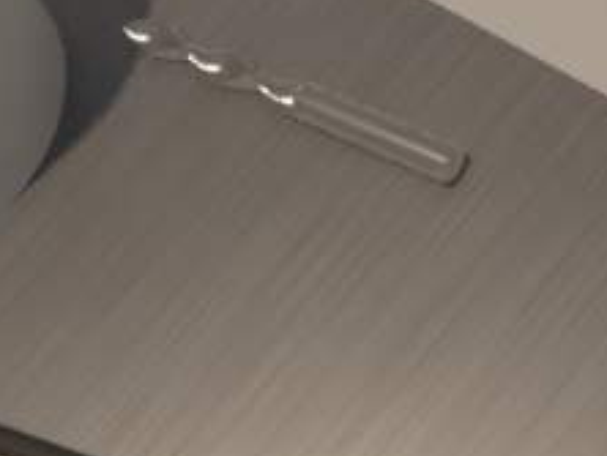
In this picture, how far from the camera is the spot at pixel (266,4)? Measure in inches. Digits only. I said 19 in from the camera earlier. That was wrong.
11.7
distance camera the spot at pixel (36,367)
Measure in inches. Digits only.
10.6
